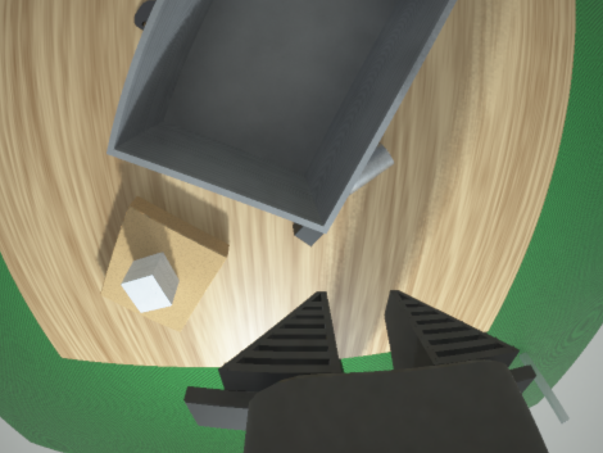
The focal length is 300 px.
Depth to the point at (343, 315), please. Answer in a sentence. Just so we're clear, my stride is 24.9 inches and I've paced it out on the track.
Its depth is about 12.4 inches.

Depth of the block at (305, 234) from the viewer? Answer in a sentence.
It's about 9.4 inches away.

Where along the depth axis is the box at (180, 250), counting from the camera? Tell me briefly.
Maybe 9.1 inches.

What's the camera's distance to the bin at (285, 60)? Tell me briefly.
Depth: 7.4 inches.

